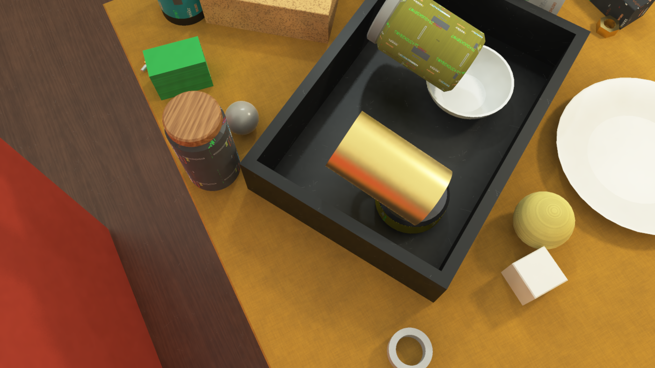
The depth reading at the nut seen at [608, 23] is 77.9 centimeters.
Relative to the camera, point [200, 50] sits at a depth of 69.7 centimeters.
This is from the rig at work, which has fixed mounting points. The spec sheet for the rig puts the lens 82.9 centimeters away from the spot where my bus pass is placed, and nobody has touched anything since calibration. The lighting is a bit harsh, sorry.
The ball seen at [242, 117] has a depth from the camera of 67.9 centimeters.
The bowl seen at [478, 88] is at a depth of 73.6 centimeters.
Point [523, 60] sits 75.8 centimeters from the camera.
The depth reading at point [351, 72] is 74.9 centimeters.
